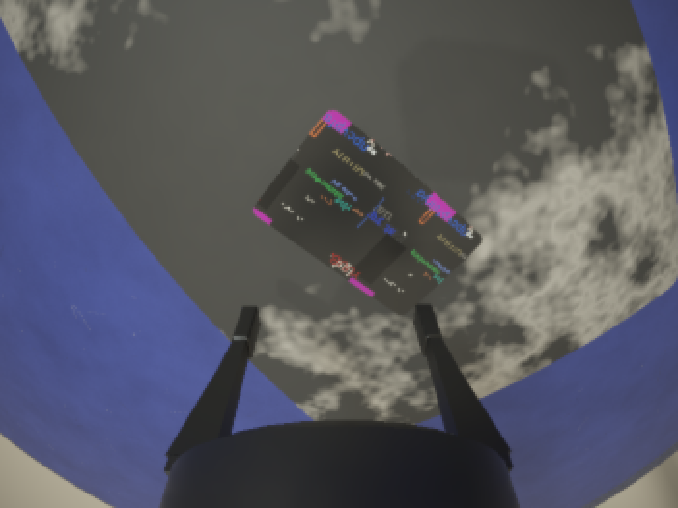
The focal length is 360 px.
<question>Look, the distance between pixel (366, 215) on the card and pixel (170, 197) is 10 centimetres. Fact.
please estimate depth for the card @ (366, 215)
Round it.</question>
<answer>The depth is 17 centimetres.</answer>
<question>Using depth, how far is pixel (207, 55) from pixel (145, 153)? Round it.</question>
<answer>I get 6 centimetres.</answer>
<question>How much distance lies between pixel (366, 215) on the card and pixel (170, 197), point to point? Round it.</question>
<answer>According to the information above, 10 centimetres.</answer>
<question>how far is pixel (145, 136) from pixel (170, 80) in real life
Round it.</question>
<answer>Straight line: 3 centimetres.</answer>
